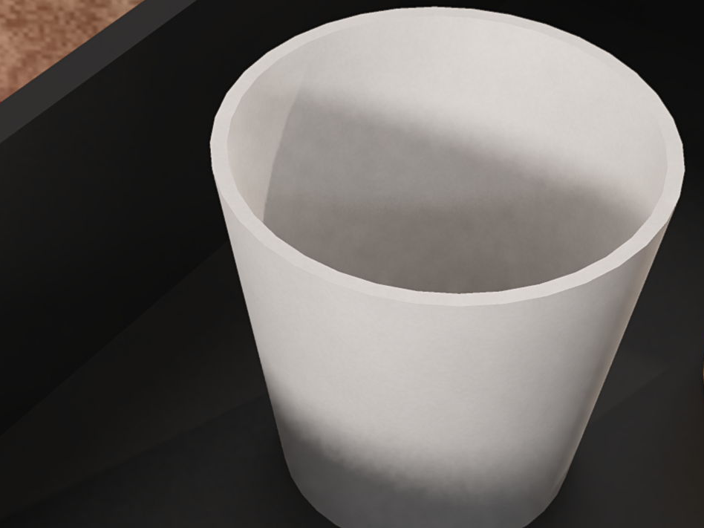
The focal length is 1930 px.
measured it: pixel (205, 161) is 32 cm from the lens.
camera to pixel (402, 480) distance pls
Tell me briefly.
27.2 cm from the camera.

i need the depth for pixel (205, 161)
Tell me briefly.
The answer is 32 cm.

